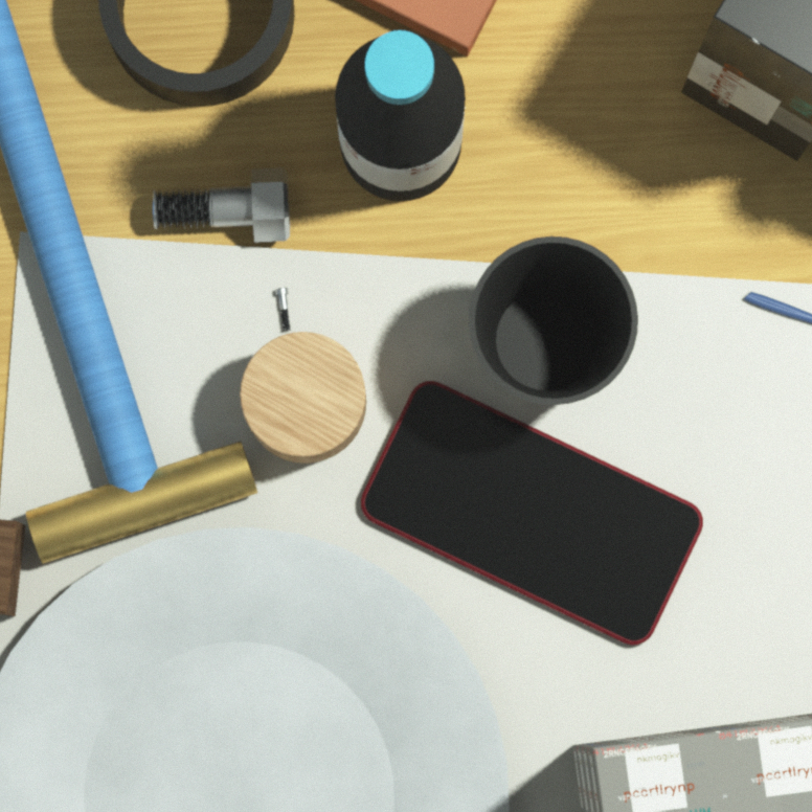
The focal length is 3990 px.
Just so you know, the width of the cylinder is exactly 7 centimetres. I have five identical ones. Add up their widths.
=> That comes to 35 centimetres.
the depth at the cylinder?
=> The camera is 226 centimetres from the cylinder.
